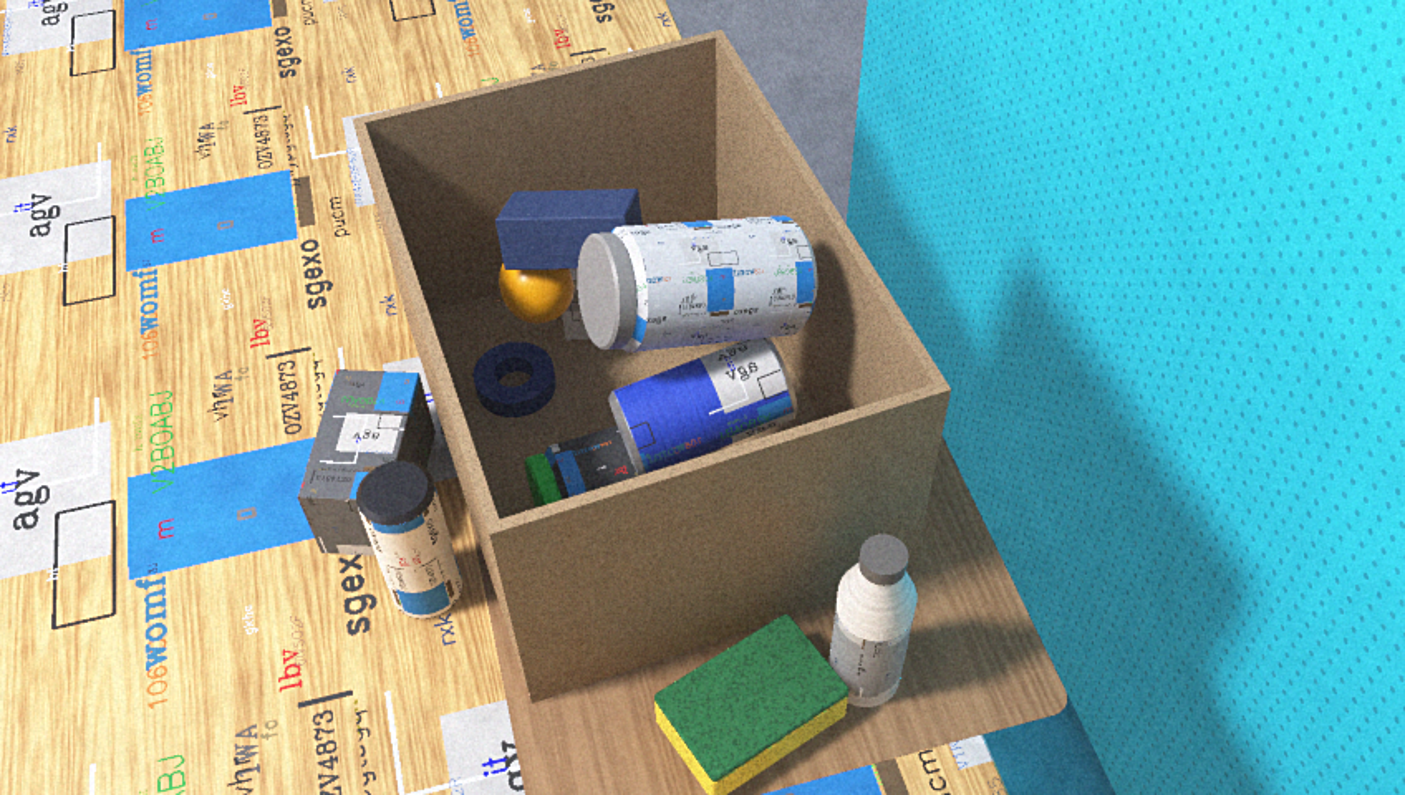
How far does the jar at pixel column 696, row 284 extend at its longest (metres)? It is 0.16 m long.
0.16 m end to end.

